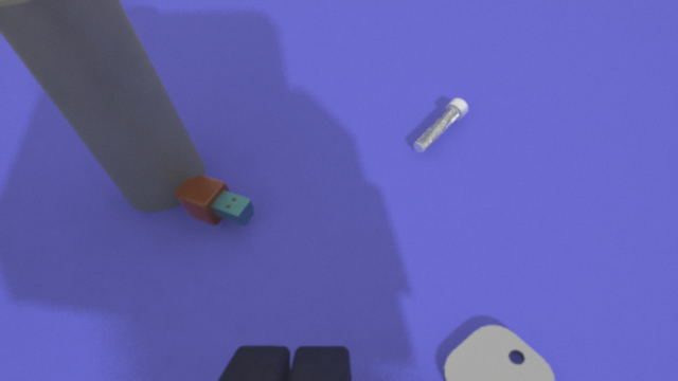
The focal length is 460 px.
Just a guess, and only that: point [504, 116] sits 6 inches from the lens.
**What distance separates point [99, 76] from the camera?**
Around 5 inches.

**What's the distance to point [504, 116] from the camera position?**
It's about 7 inches away.

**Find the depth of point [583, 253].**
Maybe 6 inches.

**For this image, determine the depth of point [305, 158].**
Maybe 7 inches.

